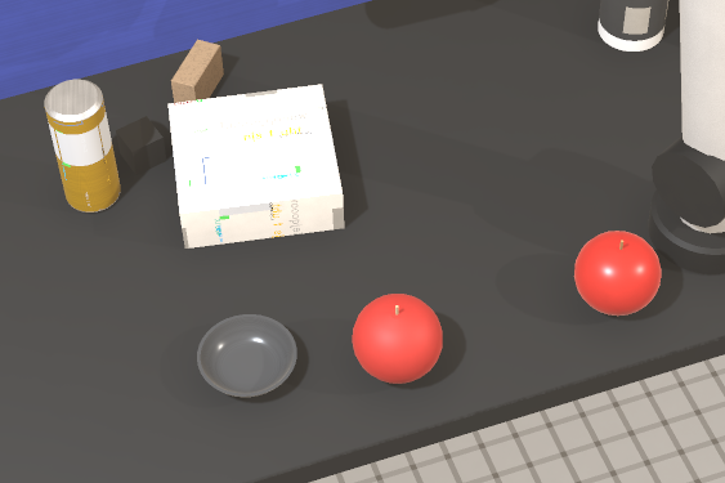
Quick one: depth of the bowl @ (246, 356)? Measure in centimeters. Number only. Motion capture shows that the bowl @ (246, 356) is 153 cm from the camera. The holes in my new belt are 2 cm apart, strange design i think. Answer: 153
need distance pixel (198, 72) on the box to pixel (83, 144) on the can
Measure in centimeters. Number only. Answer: 18
